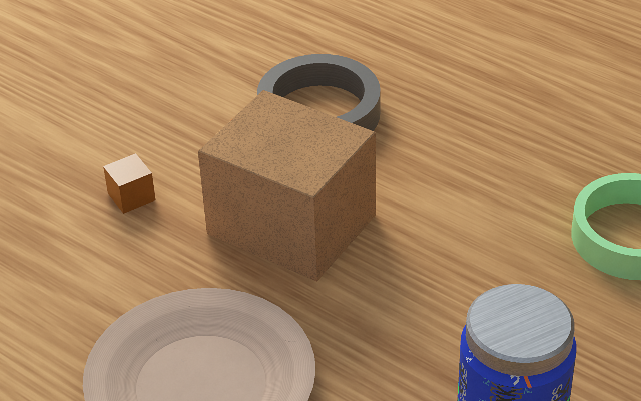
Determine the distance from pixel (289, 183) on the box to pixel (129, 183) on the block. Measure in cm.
Just about 15.4 cm.
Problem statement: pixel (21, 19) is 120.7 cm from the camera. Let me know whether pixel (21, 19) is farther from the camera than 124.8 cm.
No
